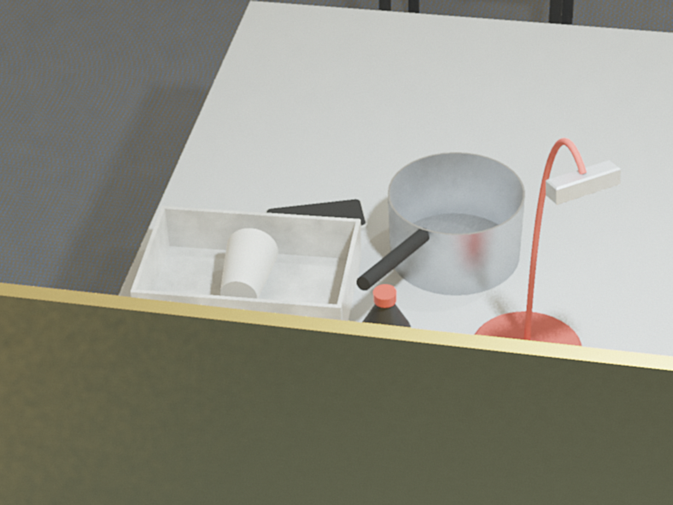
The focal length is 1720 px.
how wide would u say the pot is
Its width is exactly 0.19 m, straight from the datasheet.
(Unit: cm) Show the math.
True size = 19.0 cm (as stated)
No estimate is needed, so the answer is 19.0 cm.
